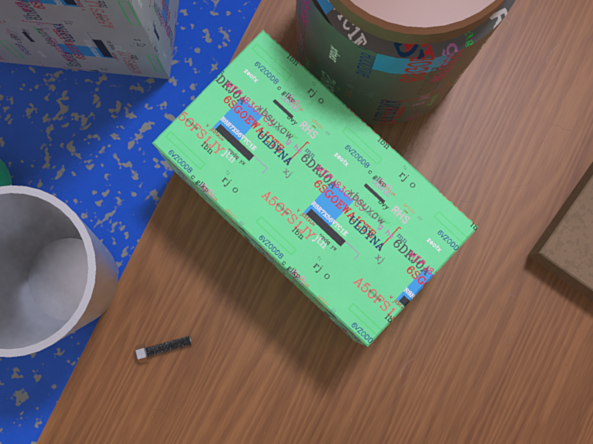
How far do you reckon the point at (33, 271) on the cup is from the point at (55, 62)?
106mm
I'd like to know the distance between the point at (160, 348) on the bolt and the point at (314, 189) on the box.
121mm
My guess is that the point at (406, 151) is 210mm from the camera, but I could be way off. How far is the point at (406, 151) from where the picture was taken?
435mm
